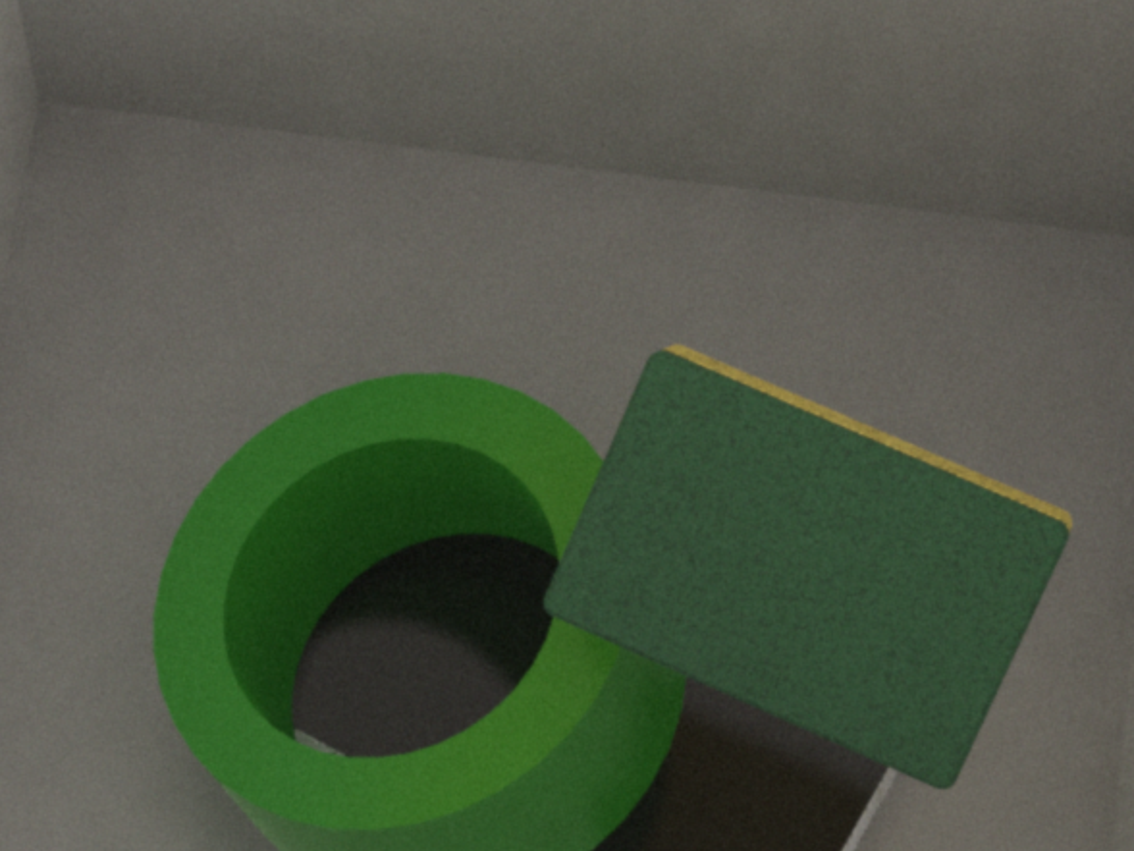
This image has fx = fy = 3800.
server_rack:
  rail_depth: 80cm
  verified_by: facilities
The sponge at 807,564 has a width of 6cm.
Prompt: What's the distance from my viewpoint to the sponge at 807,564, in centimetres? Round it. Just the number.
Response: 76

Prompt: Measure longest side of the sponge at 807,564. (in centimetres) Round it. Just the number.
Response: 9

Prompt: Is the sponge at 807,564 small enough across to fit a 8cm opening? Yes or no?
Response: yes

